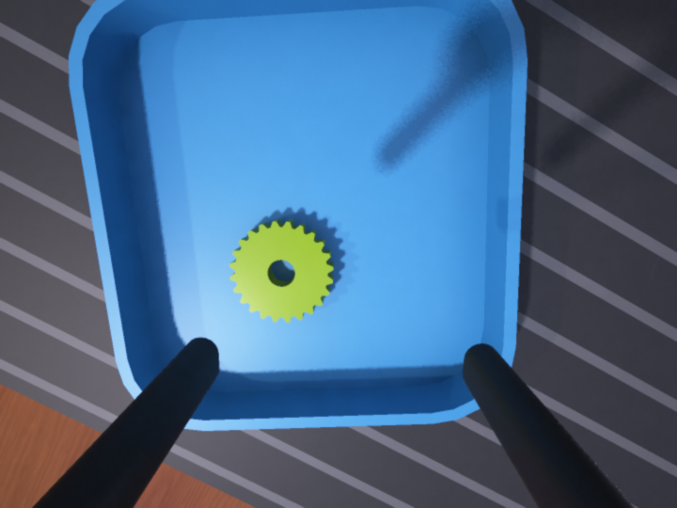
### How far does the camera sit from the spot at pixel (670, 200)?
around 0.222 metres

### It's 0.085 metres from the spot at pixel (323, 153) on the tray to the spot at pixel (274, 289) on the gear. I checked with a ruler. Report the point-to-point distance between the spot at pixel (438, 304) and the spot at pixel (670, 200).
around 0.15 metres

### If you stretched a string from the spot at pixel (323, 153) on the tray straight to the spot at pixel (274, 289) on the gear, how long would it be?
0.085 metres

